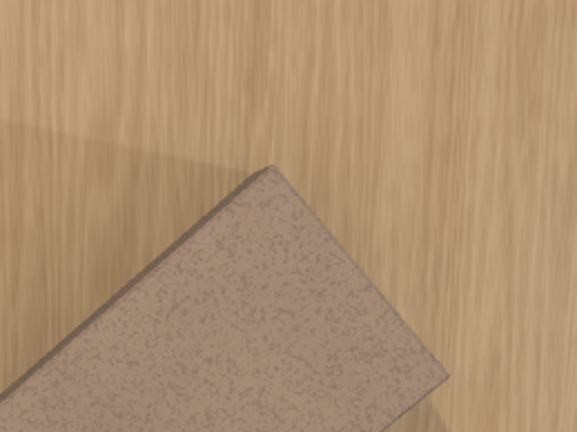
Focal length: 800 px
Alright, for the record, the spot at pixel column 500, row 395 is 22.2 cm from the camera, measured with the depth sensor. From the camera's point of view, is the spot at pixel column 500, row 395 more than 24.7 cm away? no
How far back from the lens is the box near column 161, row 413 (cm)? The z-distance from the camera to the box near column 161, row 413 is 15.4 cm.
